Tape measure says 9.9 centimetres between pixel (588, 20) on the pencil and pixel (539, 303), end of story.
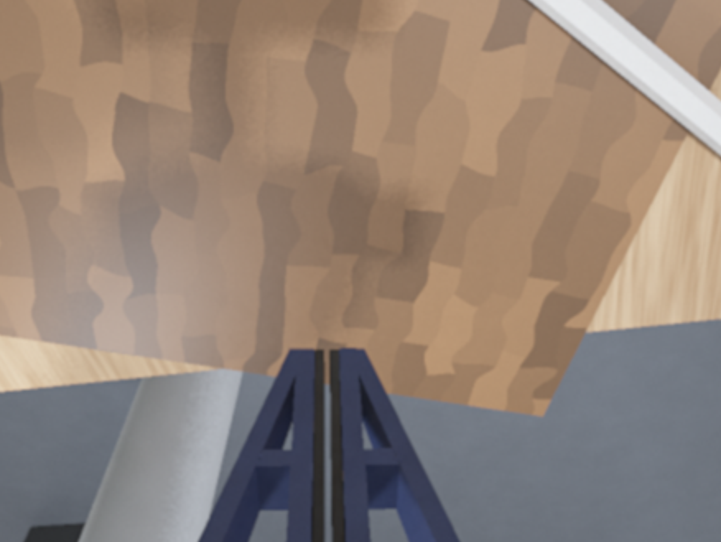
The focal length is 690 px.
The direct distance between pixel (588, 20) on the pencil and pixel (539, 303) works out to 9.9 centimetres.
